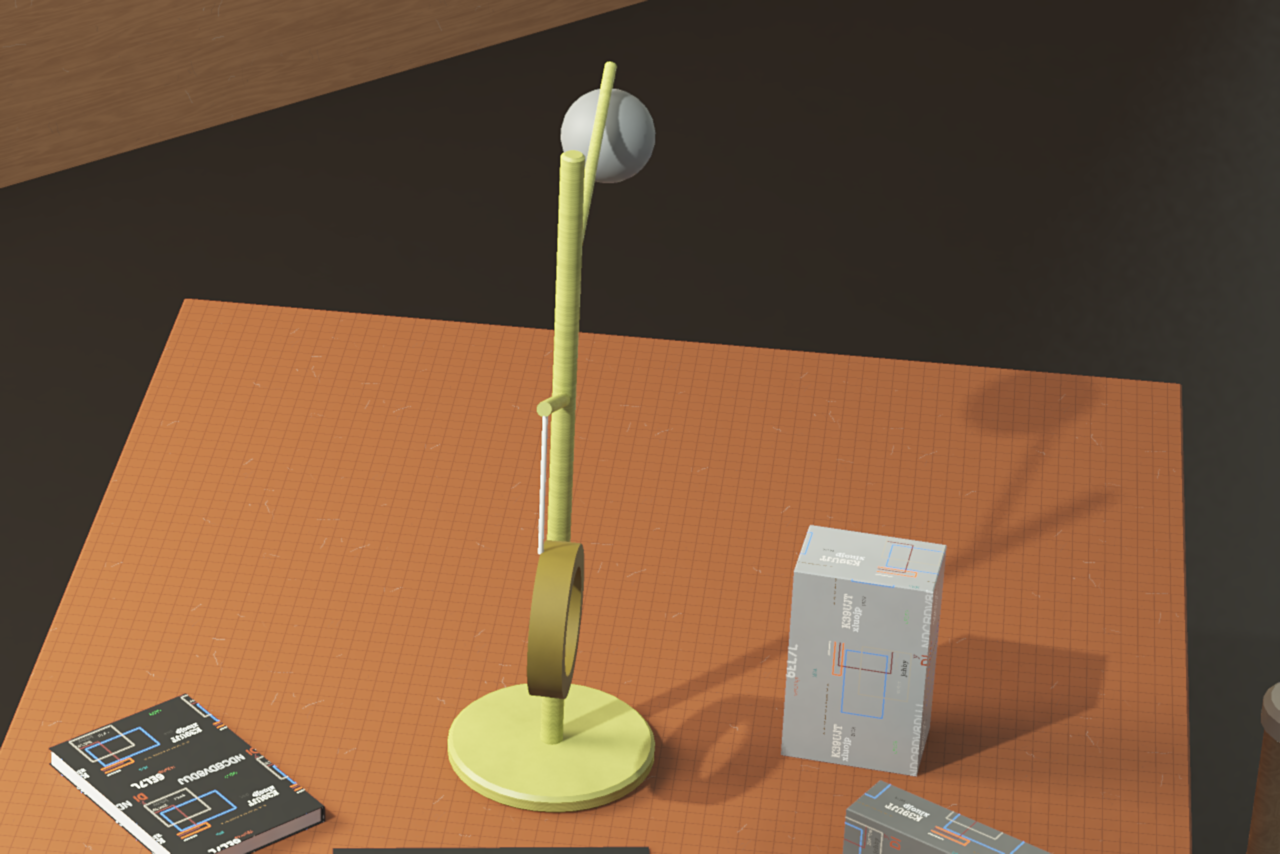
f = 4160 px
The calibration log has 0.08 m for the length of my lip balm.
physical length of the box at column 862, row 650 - 0.17 m
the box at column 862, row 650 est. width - 0.1 m
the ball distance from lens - 2.91 m
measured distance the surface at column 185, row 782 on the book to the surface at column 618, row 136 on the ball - 0.55 m
